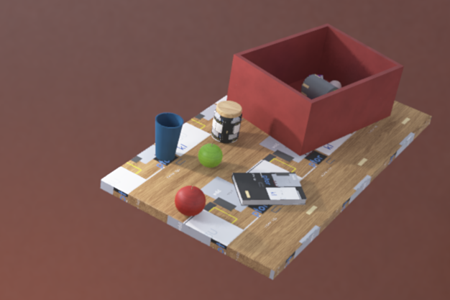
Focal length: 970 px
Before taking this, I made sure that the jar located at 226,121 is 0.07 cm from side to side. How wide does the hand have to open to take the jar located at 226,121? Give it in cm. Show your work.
0.07 cm can't be right, so I'll go by the picture.
Depth ≈ 261.5 cm
Edges: (214, 119), (240, 124)
Span in the image = √((240 − 214)² + (124 − 119)²) = 26 px
Real span = depth × span in the image / focal length = 261.5 × 26 / 970 = 7.0 cm
